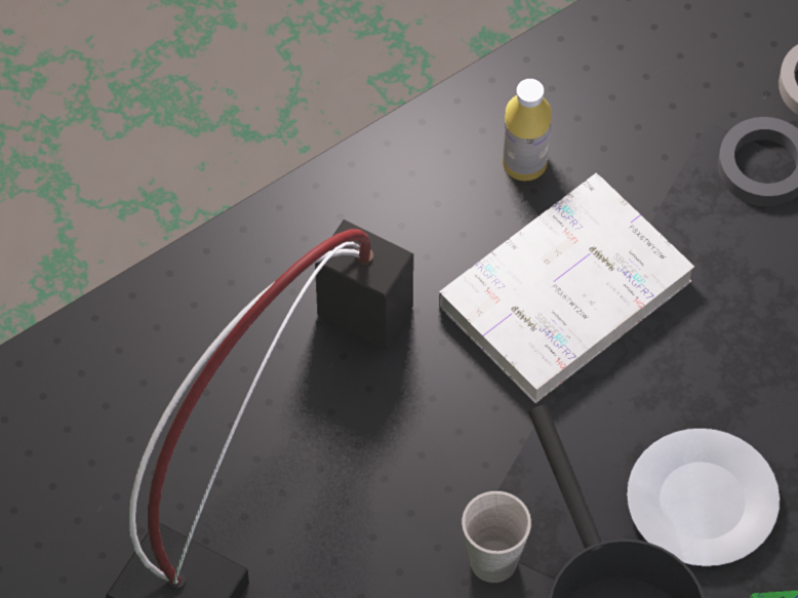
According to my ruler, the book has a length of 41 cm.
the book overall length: 41 cm
